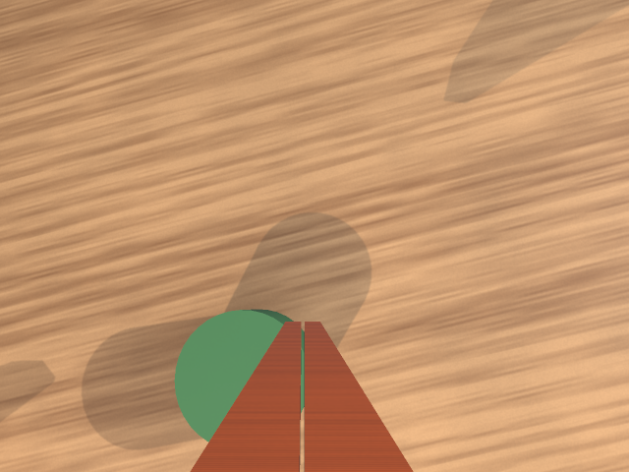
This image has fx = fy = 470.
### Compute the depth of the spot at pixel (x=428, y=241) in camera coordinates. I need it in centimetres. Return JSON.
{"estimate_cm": 18.7}

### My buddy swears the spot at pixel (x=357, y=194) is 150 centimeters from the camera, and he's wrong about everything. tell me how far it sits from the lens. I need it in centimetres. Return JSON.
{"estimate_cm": 19.2}

